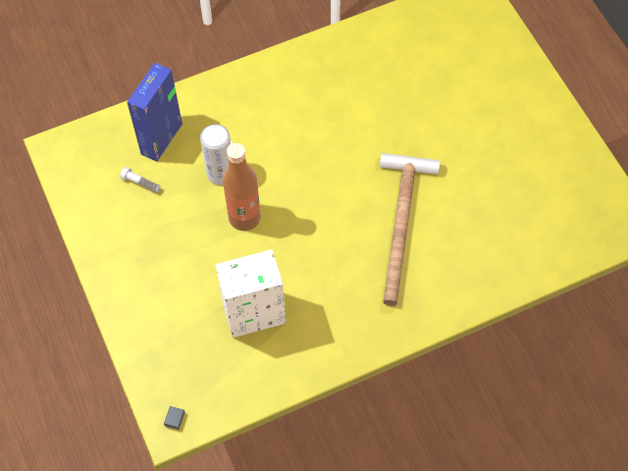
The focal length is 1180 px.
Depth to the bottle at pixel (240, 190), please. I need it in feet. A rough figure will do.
About 7ft.
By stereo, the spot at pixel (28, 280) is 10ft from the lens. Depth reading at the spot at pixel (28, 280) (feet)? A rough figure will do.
10ft.
